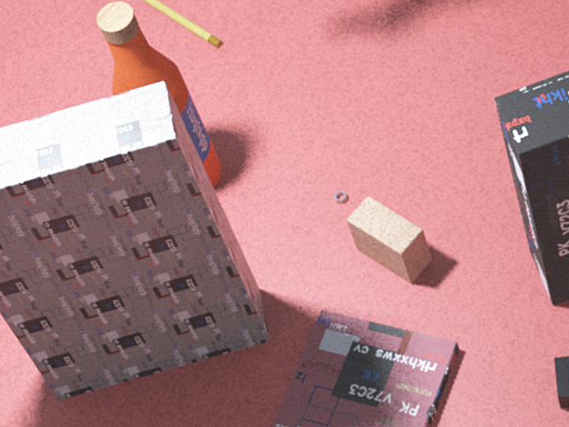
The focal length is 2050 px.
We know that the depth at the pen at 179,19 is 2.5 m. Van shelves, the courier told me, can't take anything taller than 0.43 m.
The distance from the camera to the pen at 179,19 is 2.5 m.
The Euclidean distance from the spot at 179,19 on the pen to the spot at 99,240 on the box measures 0.54 m.
